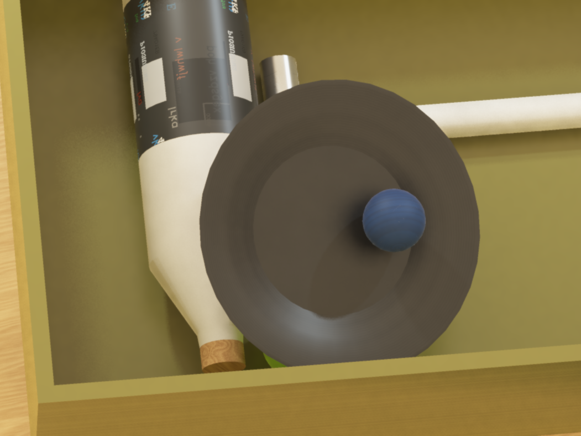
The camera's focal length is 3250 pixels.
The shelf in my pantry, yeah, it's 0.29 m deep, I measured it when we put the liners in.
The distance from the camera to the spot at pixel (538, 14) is 2.39 m.
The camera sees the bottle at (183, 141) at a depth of 2.24 m.
